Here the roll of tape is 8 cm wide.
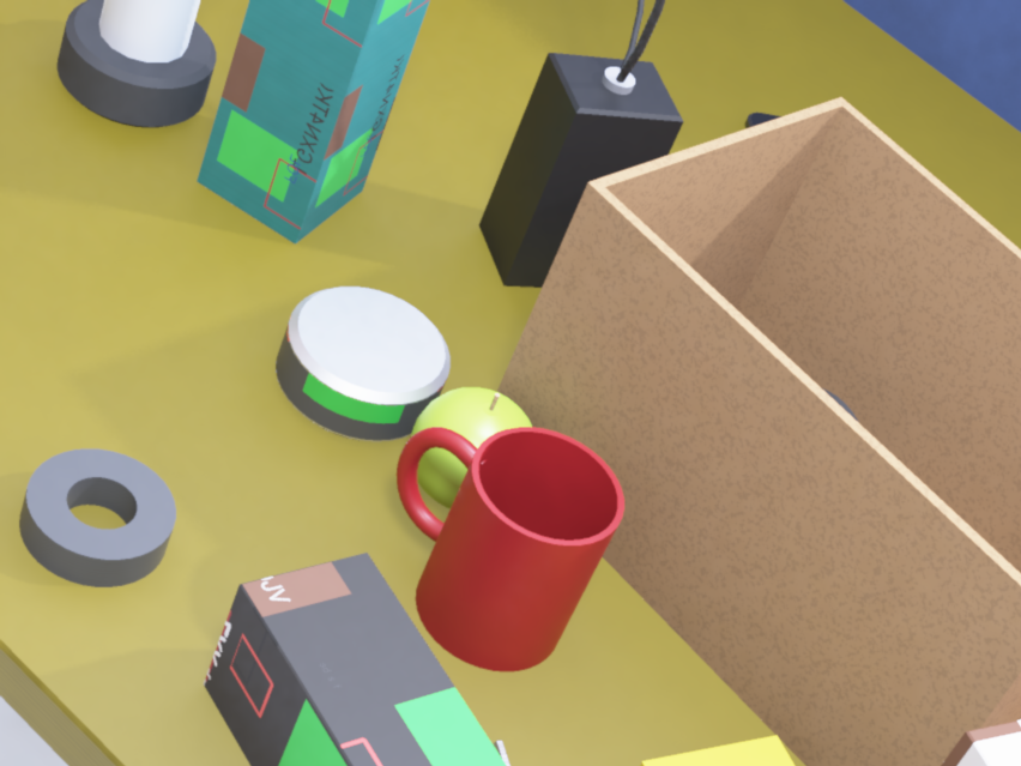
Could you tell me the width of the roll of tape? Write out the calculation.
Actual span = 8.0 cm (your figure)
There's nothing to calculate: the width is 8.0 cm.
